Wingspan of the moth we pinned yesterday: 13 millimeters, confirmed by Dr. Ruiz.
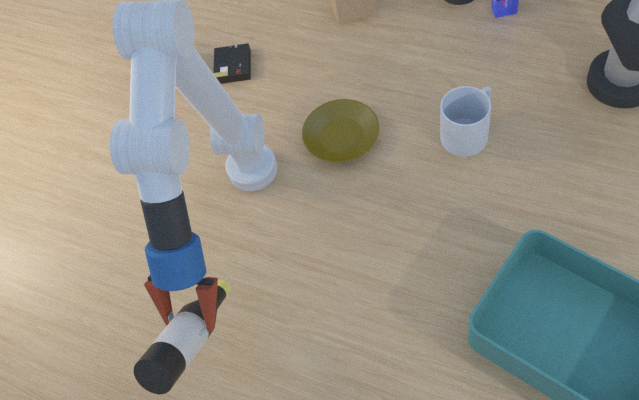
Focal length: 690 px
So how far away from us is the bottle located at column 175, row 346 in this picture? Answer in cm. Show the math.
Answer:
True size: about 13.3 cm
Opposite edges: (143, 387), (203, 316)
Size in pixels = sqrt((203 - 143)^2 + (387 - 316)^2) = 93 px
Distance from the camera = focal length * true size / size in pixels = 690 * 13.3 / 93 = 98.7 cm
